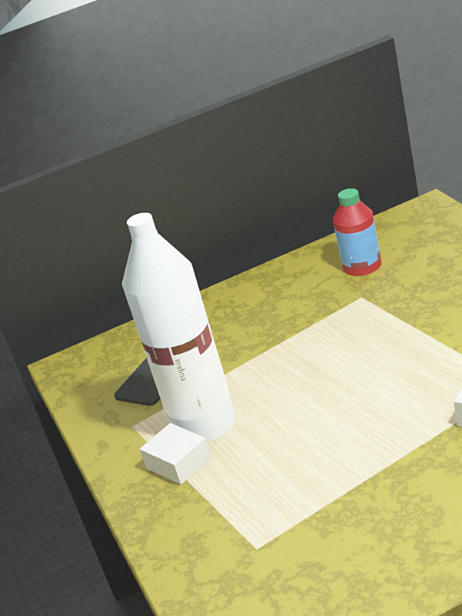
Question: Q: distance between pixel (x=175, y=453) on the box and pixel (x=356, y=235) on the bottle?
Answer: About 18.6 inches, straight-line.

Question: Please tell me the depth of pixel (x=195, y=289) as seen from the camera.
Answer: 52.8 inches or so.

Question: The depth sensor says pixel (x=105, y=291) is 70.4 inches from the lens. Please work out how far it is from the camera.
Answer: 70.4 inches, going by the figure you gave.

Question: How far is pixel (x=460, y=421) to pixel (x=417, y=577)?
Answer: Straight line: 9.6 inches.

